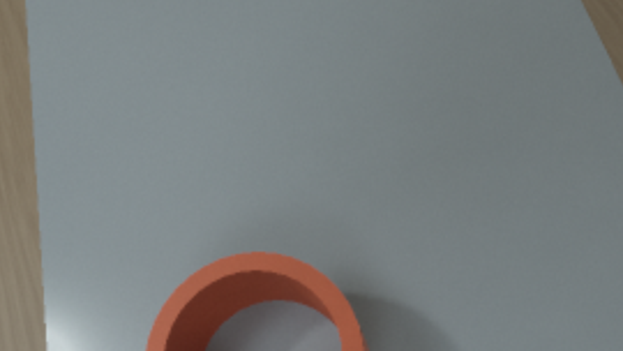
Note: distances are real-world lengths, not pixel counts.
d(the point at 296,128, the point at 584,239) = 152 mm
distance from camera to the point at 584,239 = 322 mm
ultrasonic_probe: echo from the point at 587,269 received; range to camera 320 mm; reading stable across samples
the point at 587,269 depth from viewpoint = 320 mm
